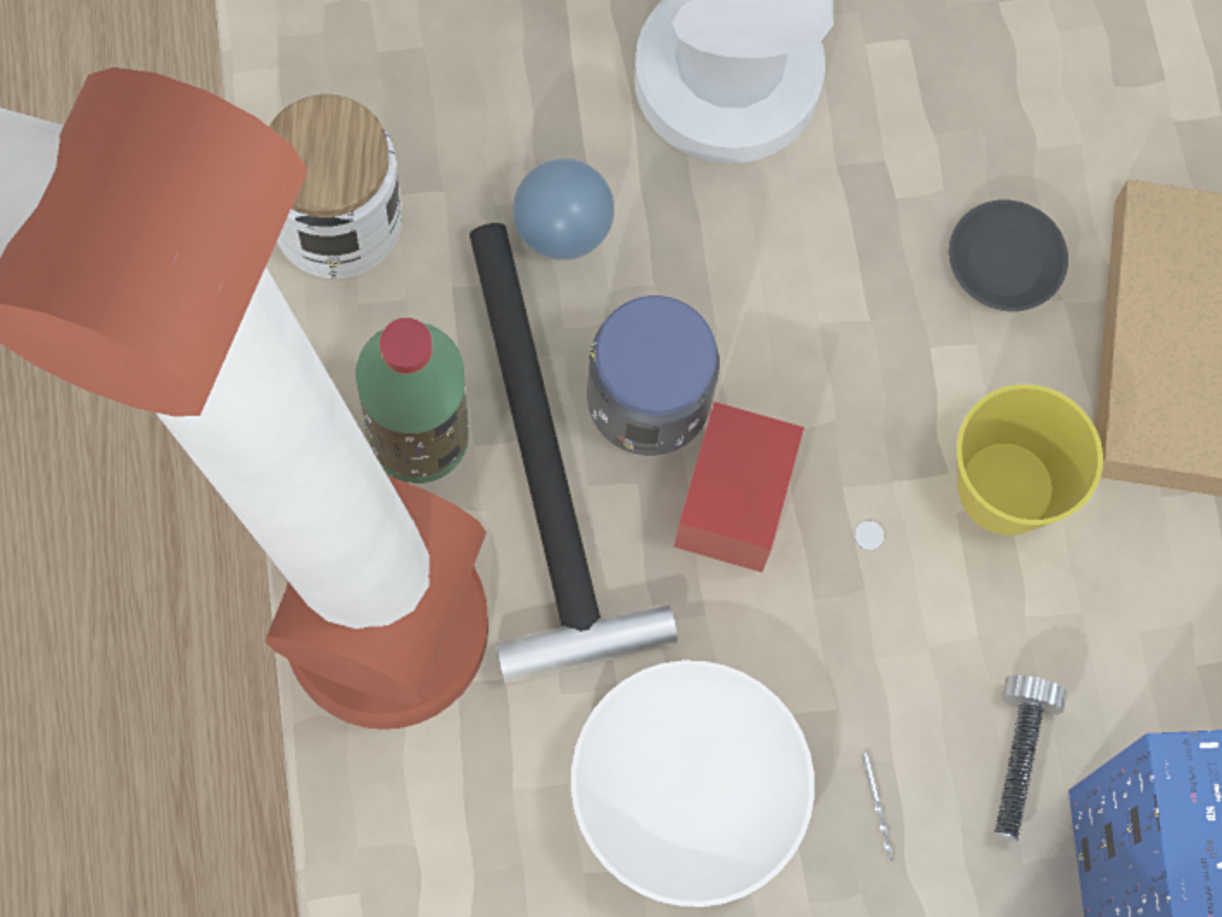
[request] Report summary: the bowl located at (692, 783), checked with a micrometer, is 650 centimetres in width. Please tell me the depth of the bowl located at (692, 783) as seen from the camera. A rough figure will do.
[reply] approx. 148 centimetres
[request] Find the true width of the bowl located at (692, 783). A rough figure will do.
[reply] Roughly 14 centimetres. The 650 centimetres figure must have the wrong number or unit.
